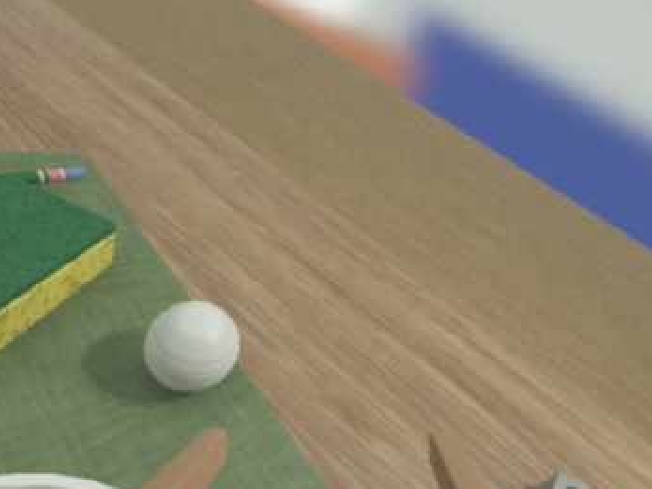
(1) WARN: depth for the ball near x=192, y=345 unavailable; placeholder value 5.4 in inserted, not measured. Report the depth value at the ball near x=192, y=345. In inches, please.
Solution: 6.6 in
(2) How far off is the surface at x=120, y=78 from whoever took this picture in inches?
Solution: 16.8 in
